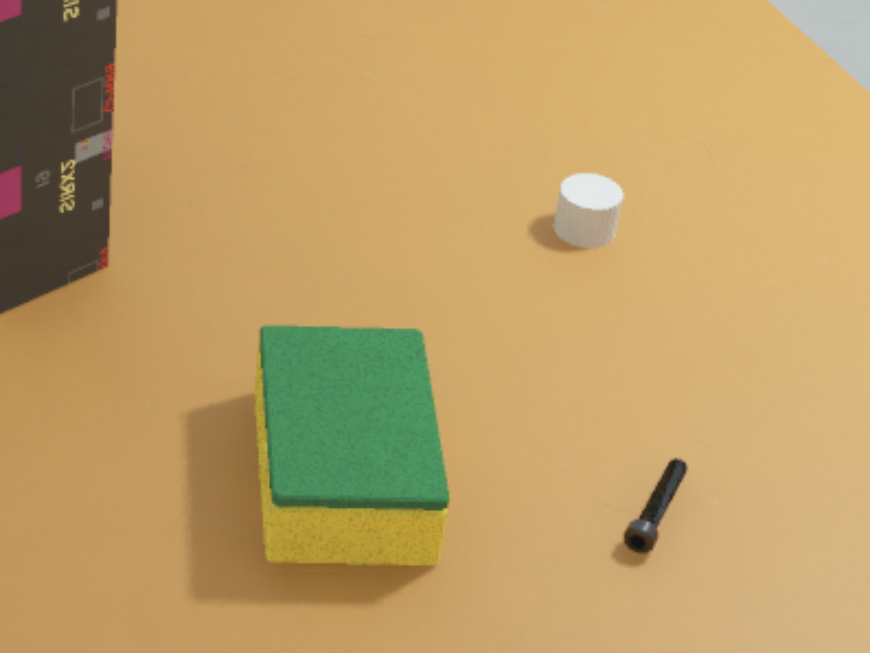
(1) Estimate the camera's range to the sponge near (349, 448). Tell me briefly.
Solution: Around 84.6 cm.
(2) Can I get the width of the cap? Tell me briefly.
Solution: I'd say 2.7 cm.
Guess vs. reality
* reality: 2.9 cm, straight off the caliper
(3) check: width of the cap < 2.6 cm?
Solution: Nope
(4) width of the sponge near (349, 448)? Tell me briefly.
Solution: 7.3 cm
